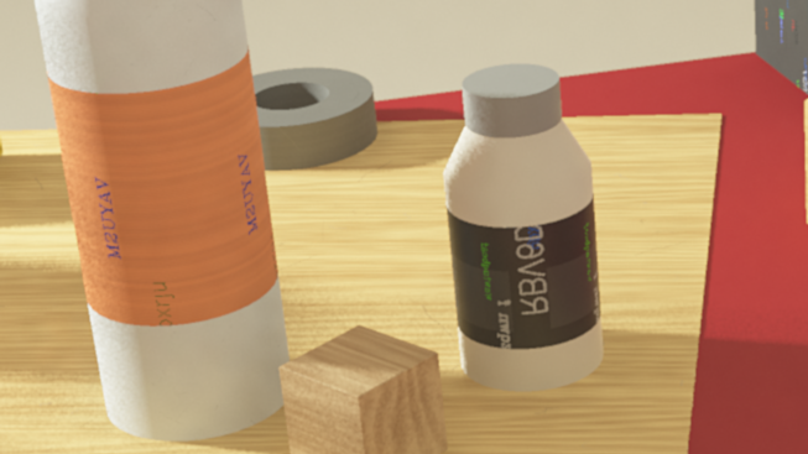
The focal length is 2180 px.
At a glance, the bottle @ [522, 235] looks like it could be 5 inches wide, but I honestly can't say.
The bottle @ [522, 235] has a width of 2 inches.
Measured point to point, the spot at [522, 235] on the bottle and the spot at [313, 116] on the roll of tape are 9 inches apart.
